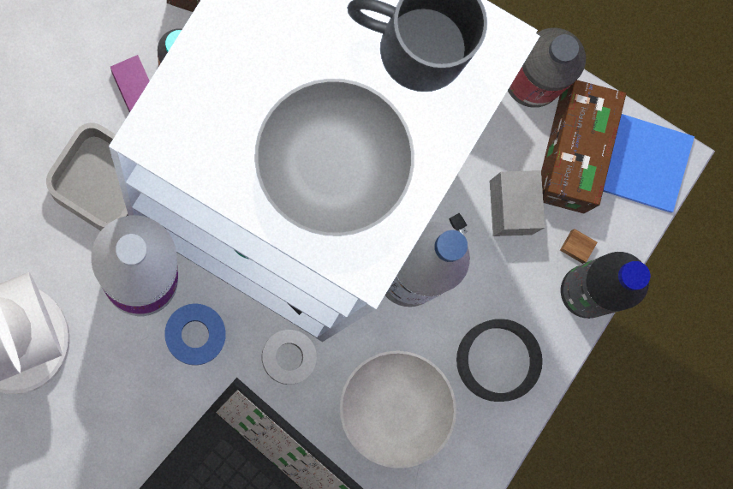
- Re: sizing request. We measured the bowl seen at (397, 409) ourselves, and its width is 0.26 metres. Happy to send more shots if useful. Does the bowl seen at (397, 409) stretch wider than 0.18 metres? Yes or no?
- yes
